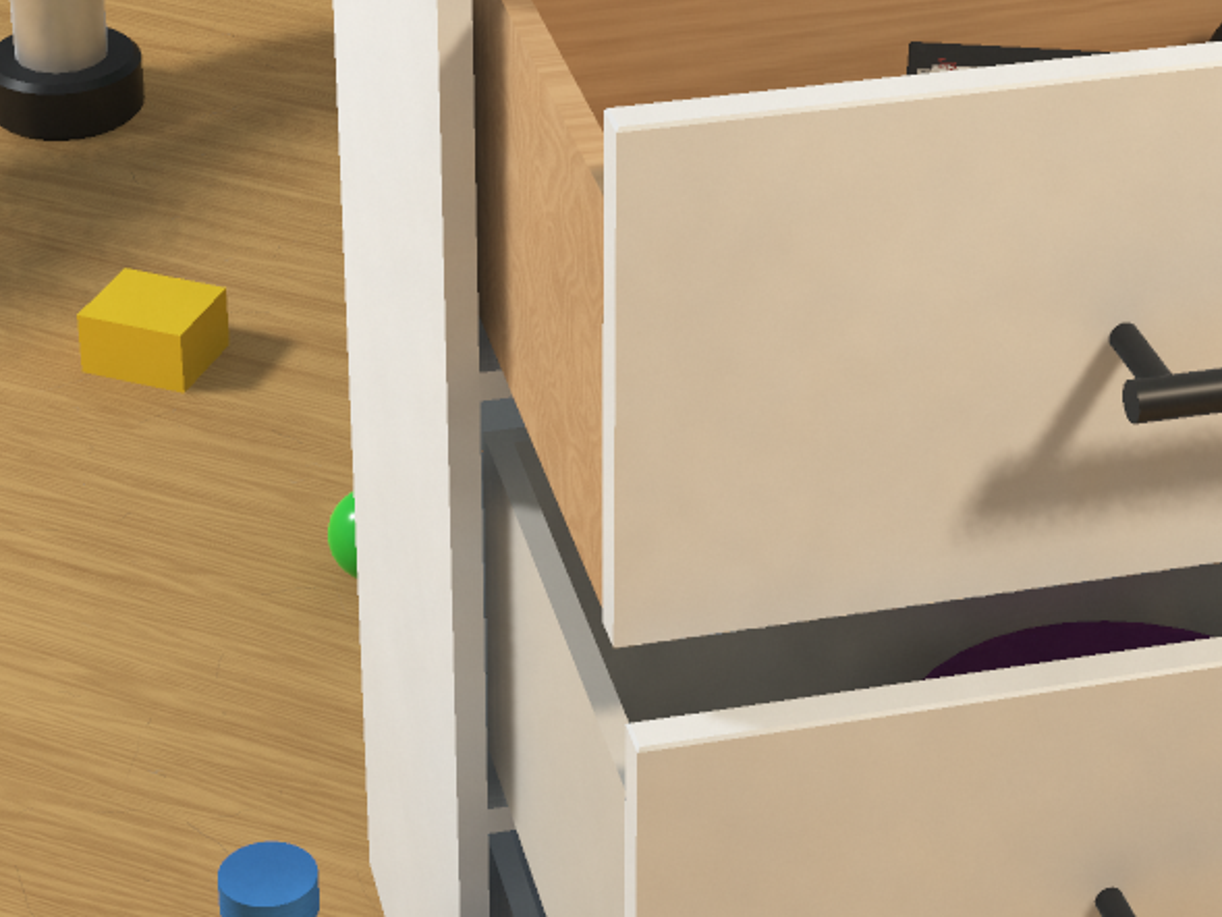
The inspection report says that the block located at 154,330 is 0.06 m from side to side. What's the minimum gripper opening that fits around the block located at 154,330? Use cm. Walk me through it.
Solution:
Physical span ≈ 6.0 cm (from the question)
Answer: 6.0 cm
